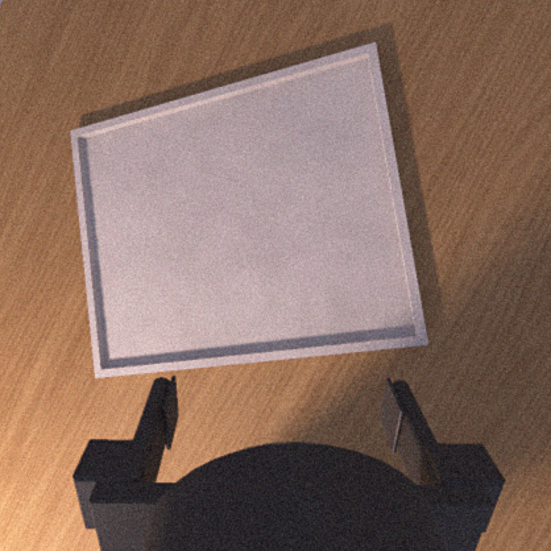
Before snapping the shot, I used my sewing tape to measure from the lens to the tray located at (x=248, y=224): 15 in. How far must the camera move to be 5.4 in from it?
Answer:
9.6 in
